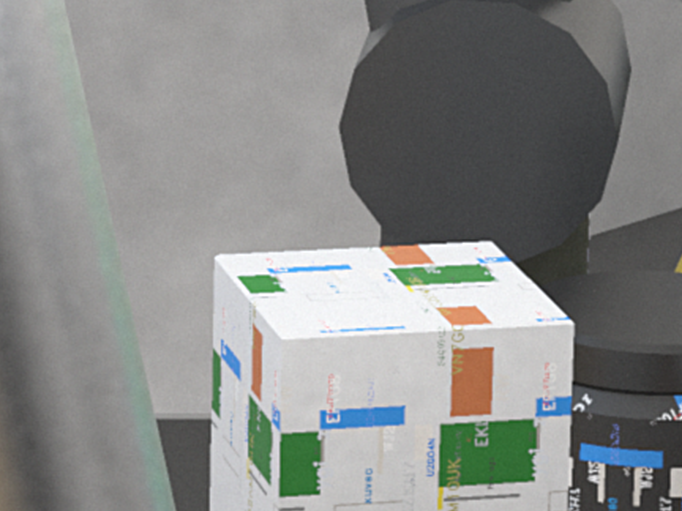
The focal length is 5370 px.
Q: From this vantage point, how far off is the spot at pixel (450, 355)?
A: 1.3 m
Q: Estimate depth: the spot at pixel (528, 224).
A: 1.61 m
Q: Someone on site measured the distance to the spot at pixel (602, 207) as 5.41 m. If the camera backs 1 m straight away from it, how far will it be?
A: 6.41 m
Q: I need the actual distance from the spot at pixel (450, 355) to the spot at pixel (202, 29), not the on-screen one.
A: 1.72 m
